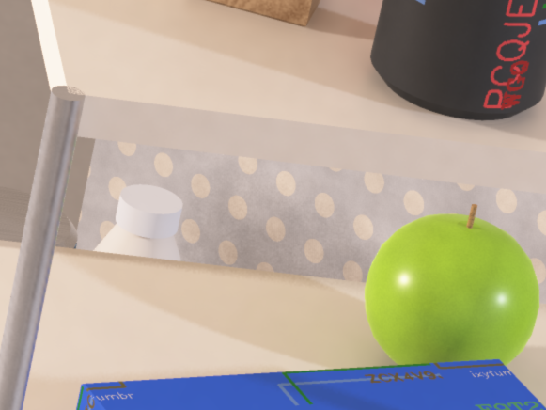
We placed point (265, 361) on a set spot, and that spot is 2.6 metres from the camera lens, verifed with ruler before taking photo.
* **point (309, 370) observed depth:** 2.6 metres.
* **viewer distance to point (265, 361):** 2.6 metres.
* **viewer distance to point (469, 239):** 2.58 metres.
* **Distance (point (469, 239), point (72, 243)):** 0.47 metres.
